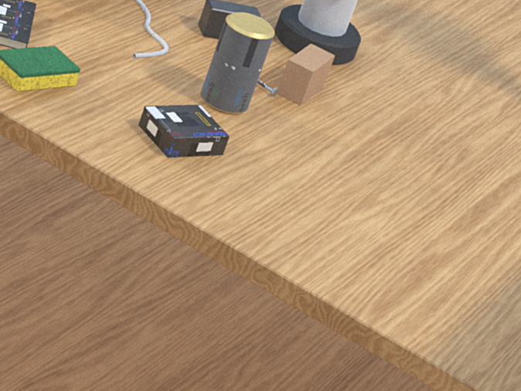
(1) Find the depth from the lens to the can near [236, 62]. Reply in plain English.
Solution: That's 237 cm.
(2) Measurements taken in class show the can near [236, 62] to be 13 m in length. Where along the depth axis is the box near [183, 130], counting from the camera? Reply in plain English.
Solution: Looks like 226 cm.
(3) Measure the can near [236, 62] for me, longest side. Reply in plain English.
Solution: That 13 m doesn't fit this picture. I'd estimate 13 cm.
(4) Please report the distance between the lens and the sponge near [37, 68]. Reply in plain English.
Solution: I'd say 228 cm.
